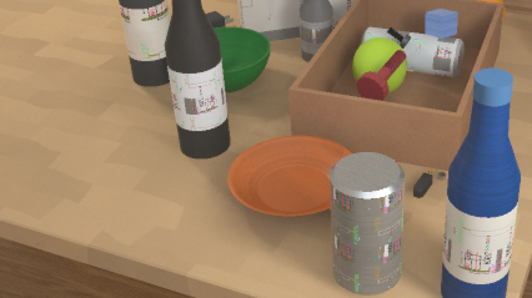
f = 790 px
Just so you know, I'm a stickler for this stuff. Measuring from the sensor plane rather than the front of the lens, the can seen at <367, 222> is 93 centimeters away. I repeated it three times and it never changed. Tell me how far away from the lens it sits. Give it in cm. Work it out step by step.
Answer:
Depth: about 93.0 cm (from the question)
There's nothing to calculate: the depth is 93.0 cm.
